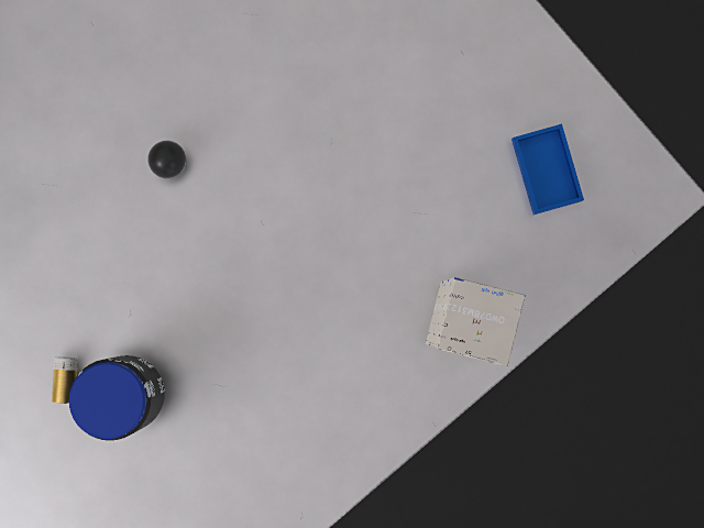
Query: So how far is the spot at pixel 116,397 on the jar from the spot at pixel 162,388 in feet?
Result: 0.4
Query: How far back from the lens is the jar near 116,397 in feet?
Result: 4.5
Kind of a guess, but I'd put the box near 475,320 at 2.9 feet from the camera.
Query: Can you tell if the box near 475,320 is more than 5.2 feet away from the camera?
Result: no
